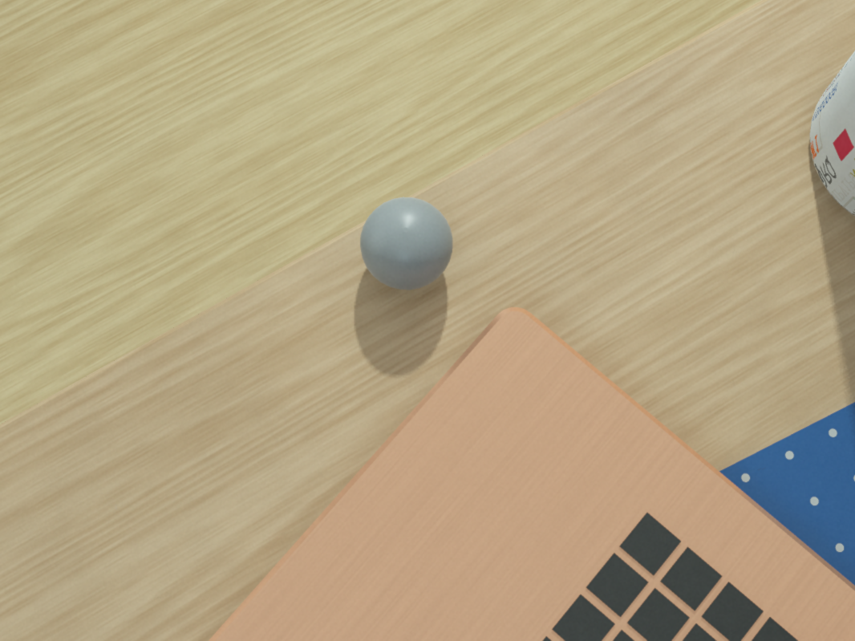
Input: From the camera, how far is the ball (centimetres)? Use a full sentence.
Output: The camera sees the ball at a depth of 44.8 centimeters.
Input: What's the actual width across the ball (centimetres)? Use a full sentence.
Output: The width of the ball is 3.3 centimeters.
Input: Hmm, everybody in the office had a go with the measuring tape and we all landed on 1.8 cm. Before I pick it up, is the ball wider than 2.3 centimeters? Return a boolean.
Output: False
